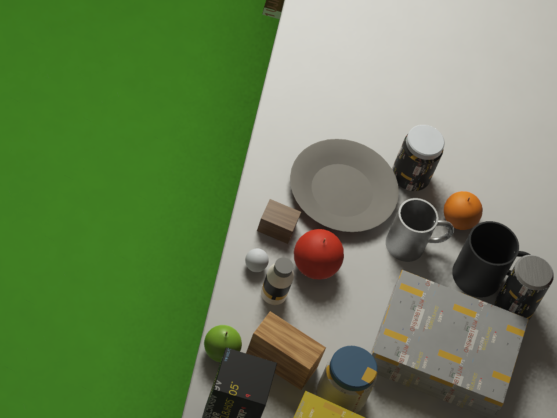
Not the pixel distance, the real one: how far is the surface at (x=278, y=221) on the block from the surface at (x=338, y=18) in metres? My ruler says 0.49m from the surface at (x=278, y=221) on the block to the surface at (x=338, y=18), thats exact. 0.49
